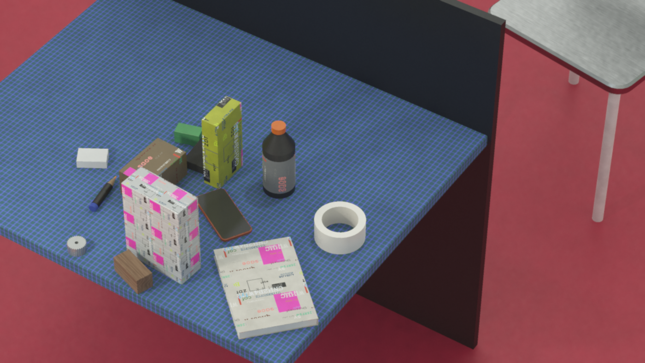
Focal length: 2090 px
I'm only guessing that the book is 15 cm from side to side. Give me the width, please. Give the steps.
Depth ≈ 419.9 cm
Opposite edges: (226, 299), (303, 276)
Size in the image = √((303 - 226)² + (299 - 276)²) = 80 px
Actual size = depth · size in the image / focal length = 419.9 · 80 / 2090 = 16.1 cm
